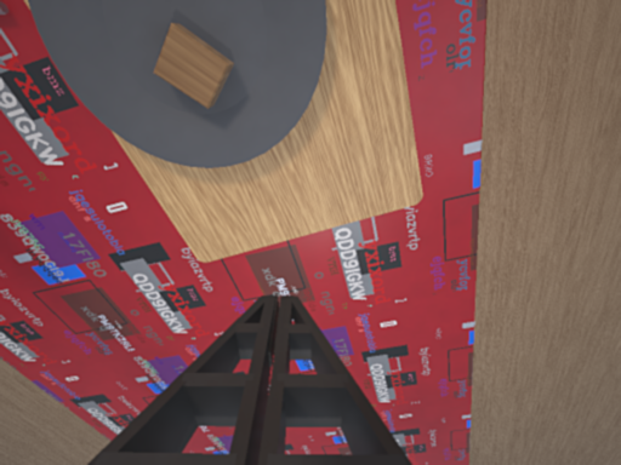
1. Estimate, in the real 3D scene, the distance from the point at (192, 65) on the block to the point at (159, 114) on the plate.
2.4 inches.
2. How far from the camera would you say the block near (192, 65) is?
9.3 inches.
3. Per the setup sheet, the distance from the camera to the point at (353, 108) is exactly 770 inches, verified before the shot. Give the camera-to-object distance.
770 inches can't be right. It looks like about 10.8 inches.
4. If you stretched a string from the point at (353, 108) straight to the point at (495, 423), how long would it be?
109.6 inches.
